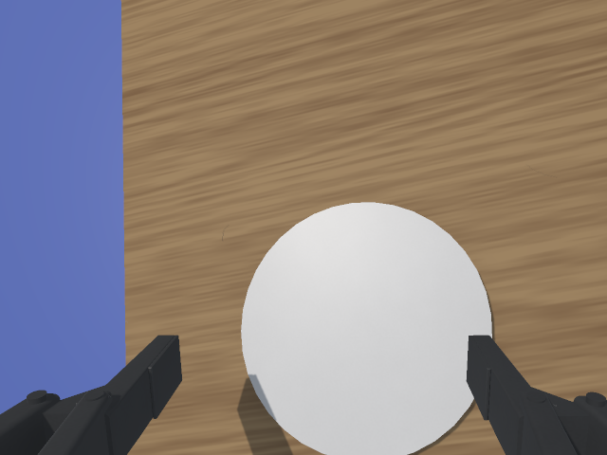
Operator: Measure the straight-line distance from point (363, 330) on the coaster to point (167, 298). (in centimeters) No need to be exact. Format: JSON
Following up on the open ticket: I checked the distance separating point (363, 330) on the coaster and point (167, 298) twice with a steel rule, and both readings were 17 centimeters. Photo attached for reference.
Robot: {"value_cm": 17}
